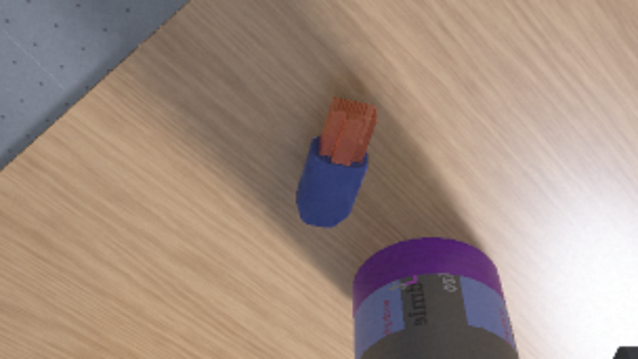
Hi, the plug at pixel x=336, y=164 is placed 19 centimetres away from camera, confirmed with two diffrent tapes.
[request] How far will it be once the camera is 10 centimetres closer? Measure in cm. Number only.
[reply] 9
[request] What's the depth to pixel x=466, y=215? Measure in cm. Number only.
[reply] 21.8
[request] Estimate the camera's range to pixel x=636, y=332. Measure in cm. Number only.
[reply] 25.3
